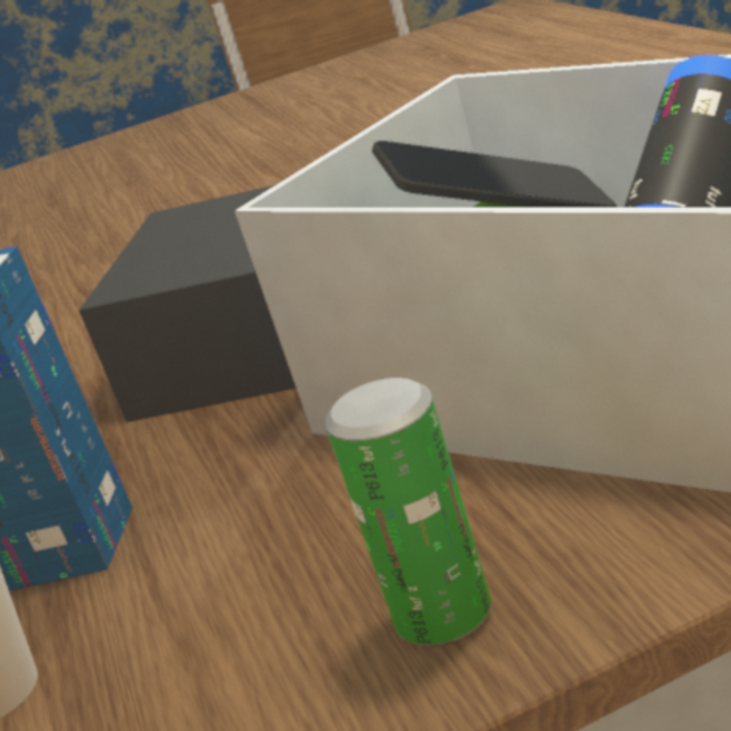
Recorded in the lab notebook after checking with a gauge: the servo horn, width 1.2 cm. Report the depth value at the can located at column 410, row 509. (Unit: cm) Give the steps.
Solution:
True size ≈ 5.1 cm
Opposite edges: (361, 529), (460, 496)
Size in the image = √((460 - 361)² + (529 - 496)²) = 104 px
Focal length ≈ 1230 px
Depth = focal length × true size / size in the image = 1230 × 5.1 / 104 = 60.3 cm
